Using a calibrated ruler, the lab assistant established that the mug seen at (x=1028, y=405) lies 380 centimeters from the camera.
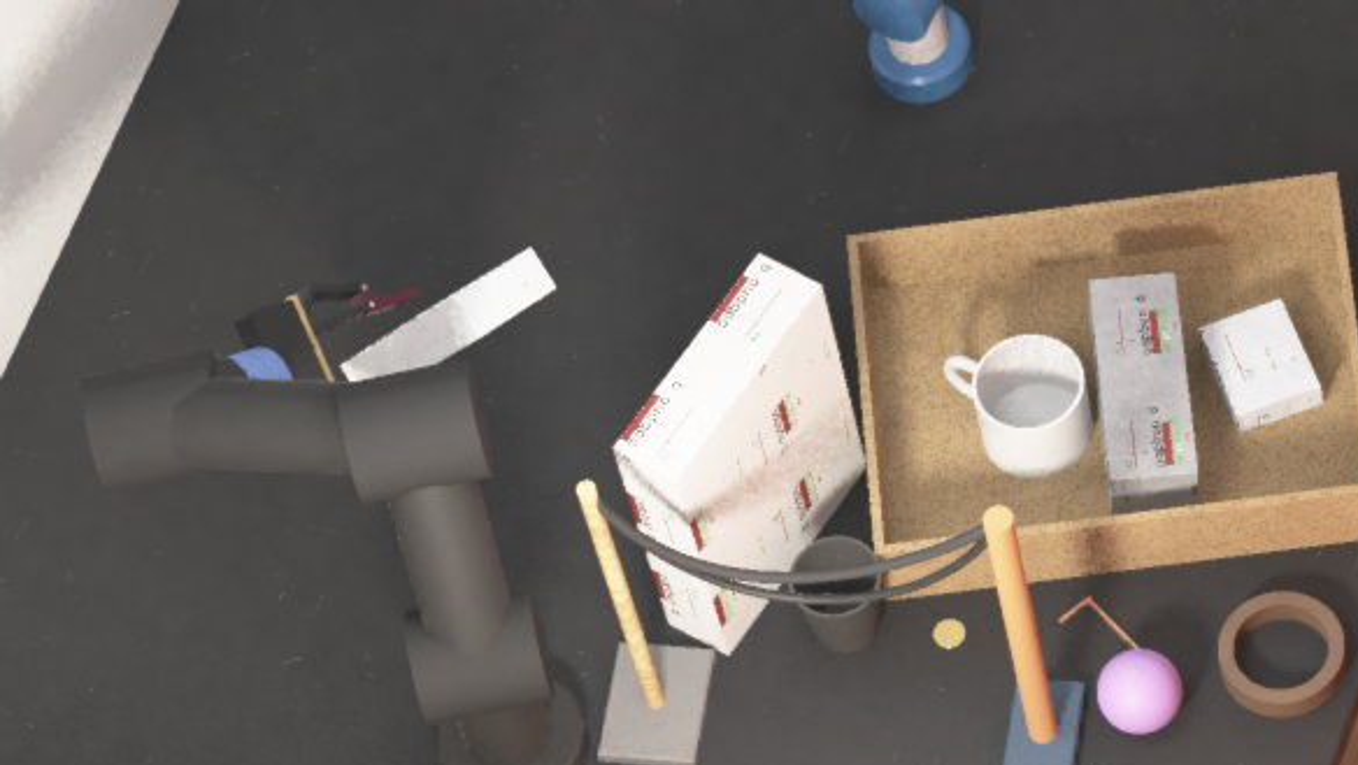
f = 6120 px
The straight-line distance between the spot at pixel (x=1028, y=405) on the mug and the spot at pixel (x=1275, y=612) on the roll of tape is 22 centimeters.
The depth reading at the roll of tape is 371 centimeters.
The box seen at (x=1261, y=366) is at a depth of 377 centimeters.
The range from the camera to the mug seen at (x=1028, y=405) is 380 centimeters.
